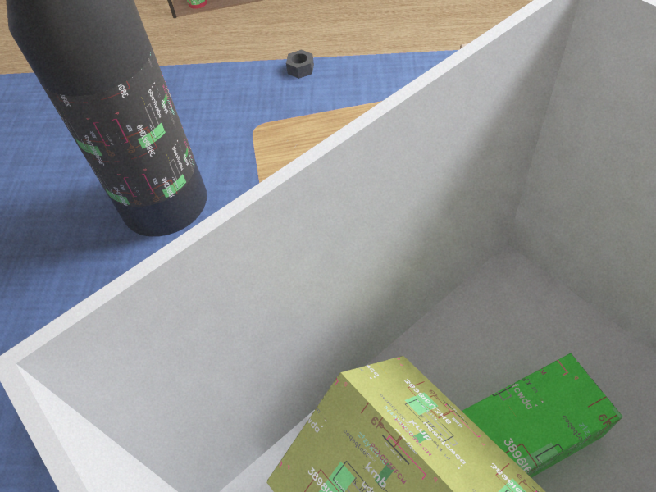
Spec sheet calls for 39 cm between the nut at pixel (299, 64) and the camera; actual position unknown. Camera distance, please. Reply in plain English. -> The distance between the lens and the nut at pixel (299, 64) is 58 cm.
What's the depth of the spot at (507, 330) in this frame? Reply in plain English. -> The spot at (507, 330) sits 41 cm from the camera.
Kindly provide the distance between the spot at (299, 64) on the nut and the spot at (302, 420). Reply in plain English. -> Measured in 3D, the distance from the spot at (299, 64) on the nut to the spot at (302, 420) is 36 cm.
